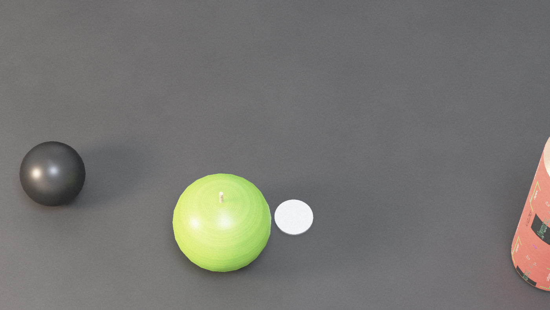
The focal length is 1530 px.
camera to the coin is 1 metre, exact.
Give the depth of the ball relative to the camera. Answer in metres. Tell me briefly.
The ball is at a depth of 0.97 metres.
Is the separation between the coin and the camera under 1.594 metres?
Yes
